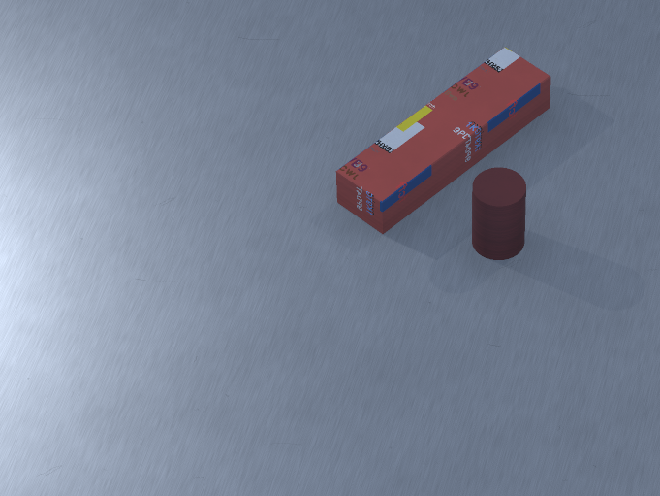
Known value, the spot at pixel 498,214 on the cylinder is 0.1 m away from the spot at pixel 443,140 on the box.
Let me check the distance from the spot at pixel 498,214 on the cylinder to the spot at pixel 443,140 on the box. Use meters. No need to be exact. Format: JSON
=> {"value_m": 0.1}
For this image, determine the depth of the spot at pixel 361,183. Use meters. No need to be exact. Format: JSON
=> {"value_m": 2.2}
